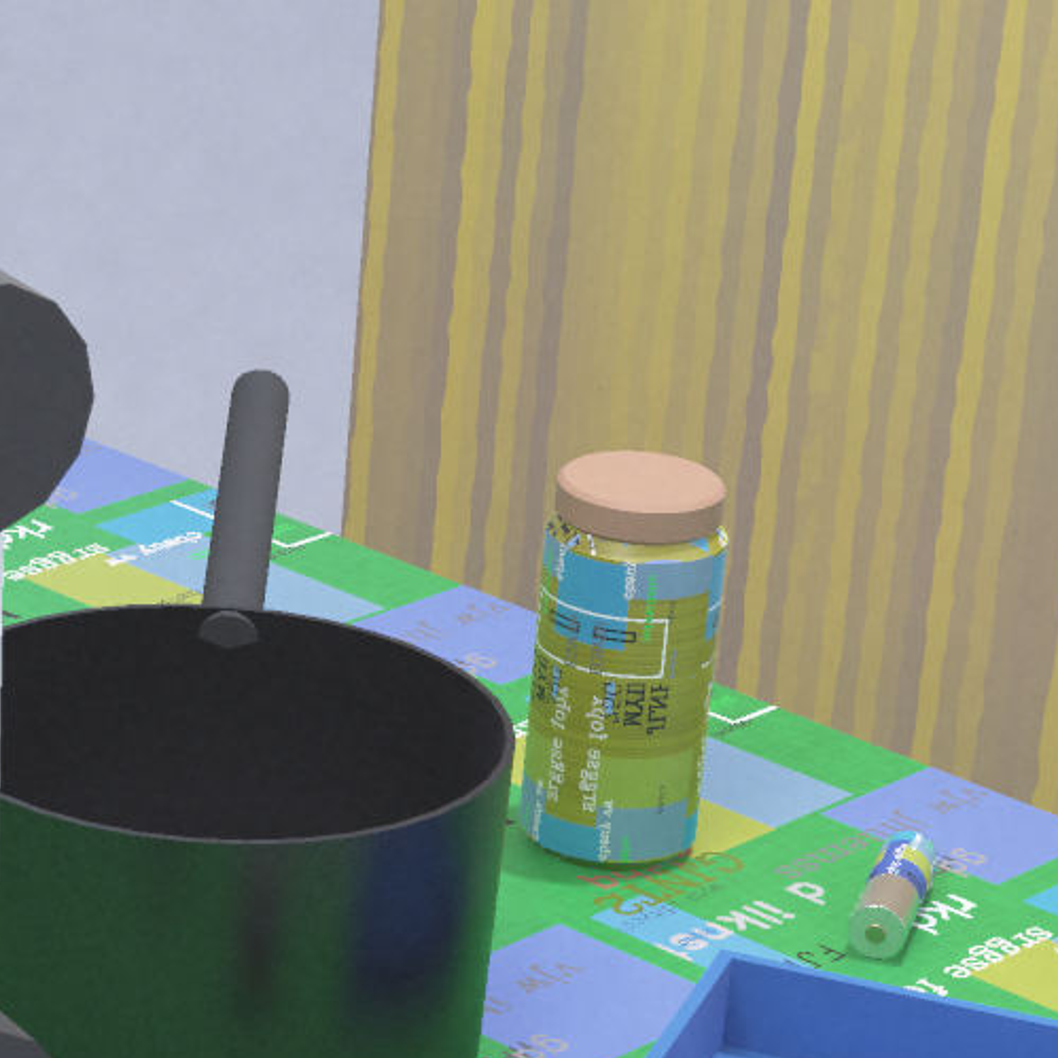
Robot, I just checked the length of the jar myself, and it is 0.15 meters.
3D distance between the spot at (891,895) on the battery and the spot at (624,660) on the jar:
0.12 meters
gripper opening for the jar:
0.06 meters
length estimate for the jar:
0.15 meters
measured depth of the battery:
1.73 meters
